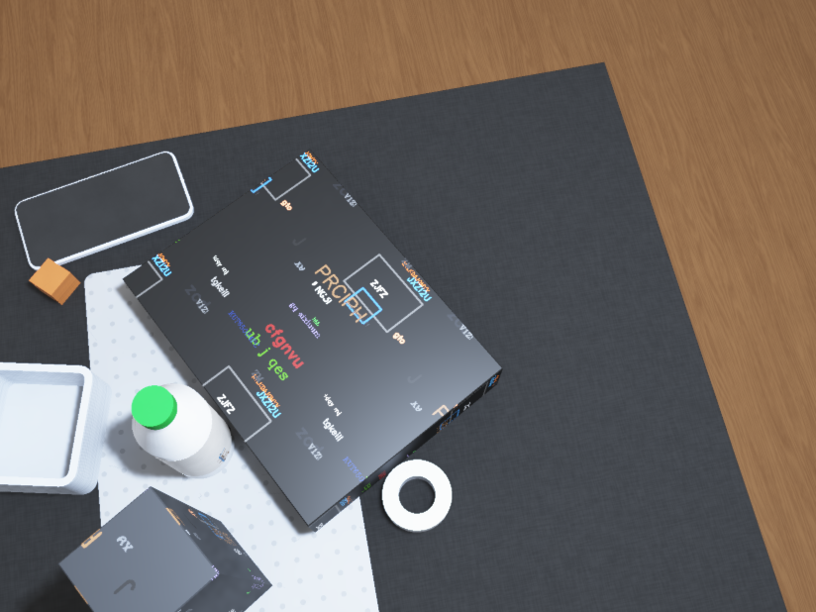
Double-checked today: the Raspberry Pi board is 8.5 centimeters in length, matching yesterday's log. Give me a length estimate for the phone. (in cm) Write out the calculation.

Distance ≈ 84.2 cm
Opposite edges: (21, 239), (183, 183)
Size in pixels = √((183 − 21)² + (239 − 183)²) = 171 px
Focal length ≈ 870 px
Physical size = distance × size in pixels ÷ focal length = 84.2 × 171 ÷ 870 = 16.5 cm
